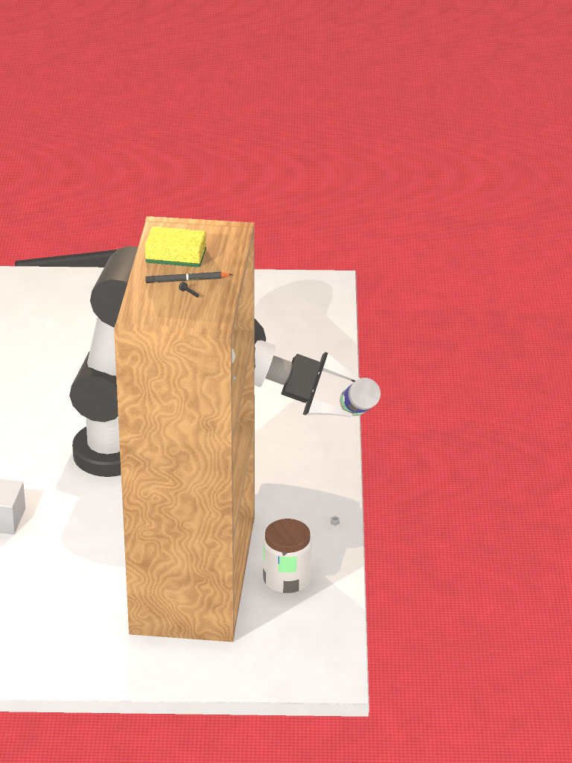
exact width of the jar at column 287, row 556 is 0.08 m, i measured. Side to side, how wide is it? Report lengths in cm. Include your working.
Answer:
True span = 8.0 cm (from the question)
There's nothing to calculate: the width is 8.0 cm.
